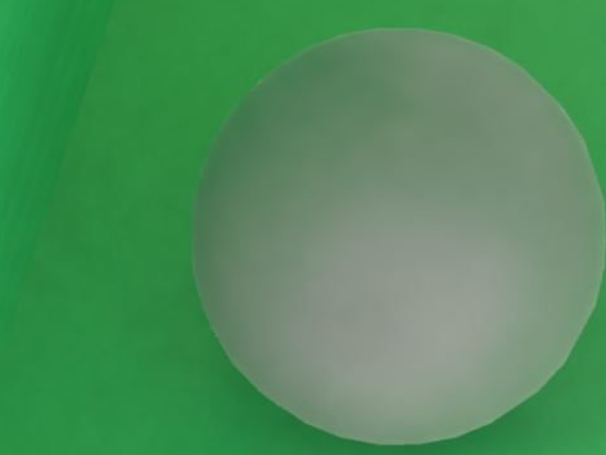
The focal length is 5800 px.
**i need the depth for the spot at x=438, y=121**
approximately 0.58 metres

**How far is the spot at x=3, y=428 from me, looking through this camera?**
approximately 0.61 metres

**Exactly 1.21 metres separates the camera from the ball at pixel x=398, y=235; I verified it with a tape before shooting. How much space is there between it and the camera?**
1.21 metres

